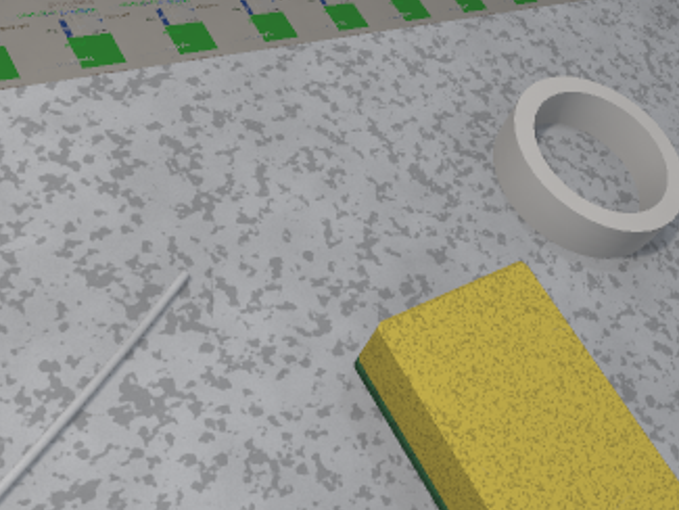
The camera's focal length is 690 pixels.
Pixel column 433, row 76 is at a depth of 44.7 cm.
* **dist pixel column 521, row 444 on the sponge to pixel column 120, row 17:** 144.7 cm.
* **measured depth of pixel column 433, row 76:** 44.7 cm.
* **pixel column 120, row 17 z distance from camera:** 150.9 cm.
